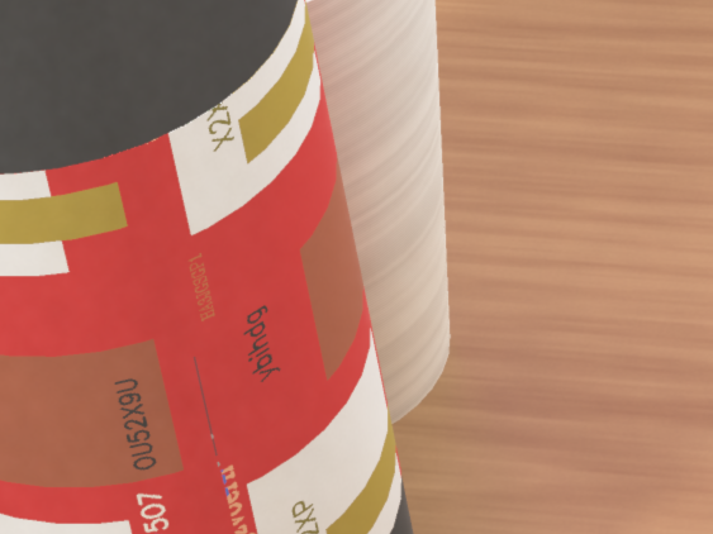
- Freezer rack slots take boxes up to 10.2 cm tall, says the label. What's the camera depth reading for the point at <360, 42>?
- approx. 116.5 cm
